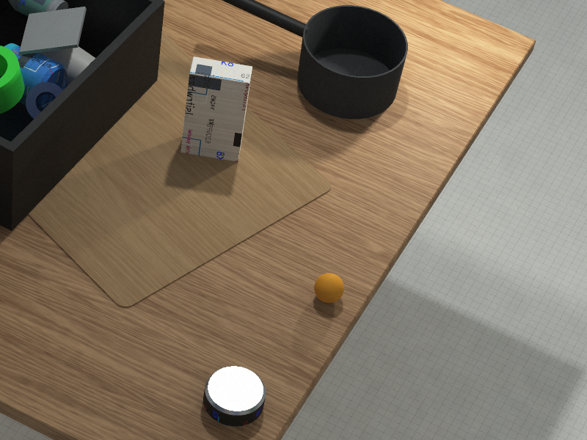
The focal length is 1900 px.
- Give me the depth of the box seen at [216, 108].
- 2.89 metres
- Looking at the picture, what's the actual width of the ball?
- 0.04 metres
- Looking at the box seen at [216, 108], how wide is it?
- 0.09 metres
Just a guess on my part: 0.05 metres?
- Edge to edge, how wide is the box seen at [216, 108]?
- 0.09 metres
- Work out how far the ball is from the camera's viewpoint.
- 2.77 metres
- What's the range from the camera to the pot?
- 3.15 metres
